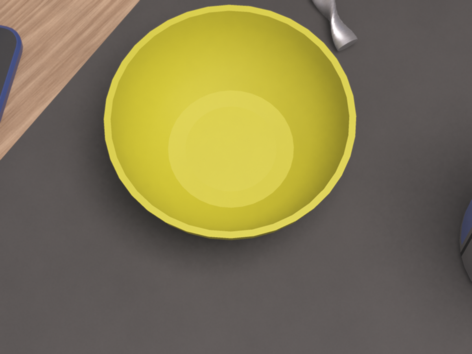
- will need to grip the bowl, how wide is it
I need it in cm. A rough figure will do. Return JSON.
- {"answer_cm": 11}
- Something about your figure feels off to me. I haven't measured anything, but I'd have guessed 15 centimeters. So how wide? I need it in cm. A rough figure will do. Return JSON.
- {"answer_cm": 11}
